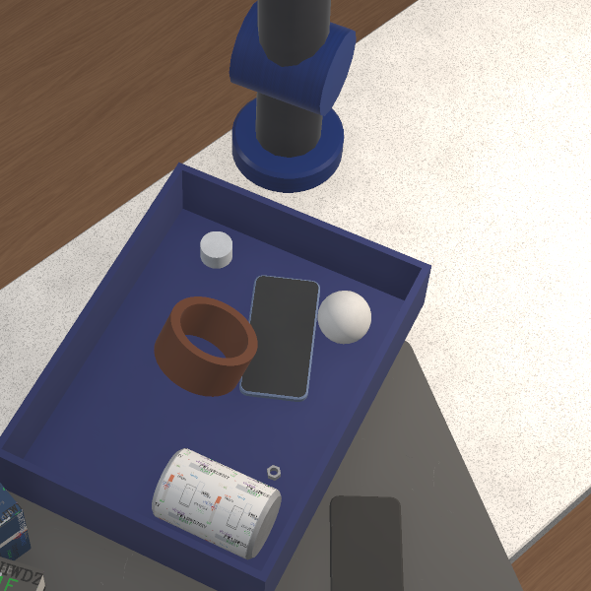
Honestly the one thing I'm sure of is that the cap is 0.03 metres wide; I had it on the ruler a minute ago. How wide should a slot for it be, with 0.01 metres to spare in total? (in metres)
0.04
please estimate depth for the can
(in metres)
1.39
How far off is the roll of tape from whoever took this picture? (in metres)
1.53
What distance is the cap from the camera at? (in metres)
1.58
